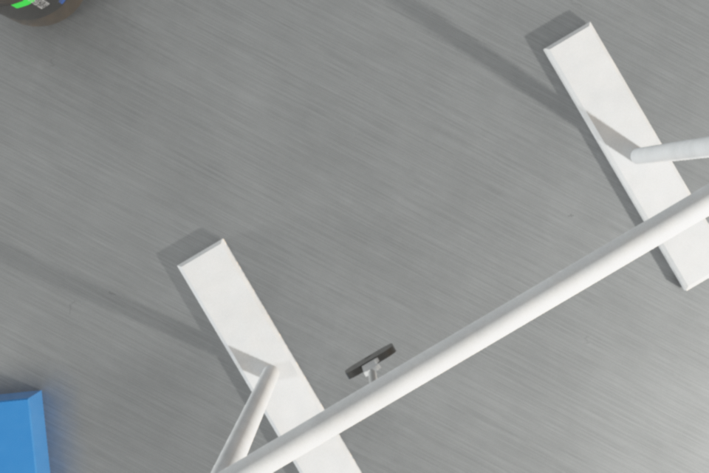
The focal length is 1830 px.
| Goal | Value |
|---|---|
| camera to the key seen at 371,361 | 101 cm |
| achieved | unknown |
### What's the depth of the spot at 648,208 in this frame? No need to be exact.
104 cm.

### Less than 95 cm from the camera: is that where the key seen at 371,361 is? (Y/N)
Y.

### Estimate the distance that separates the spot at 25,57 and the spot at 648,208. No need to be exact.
37 cm.

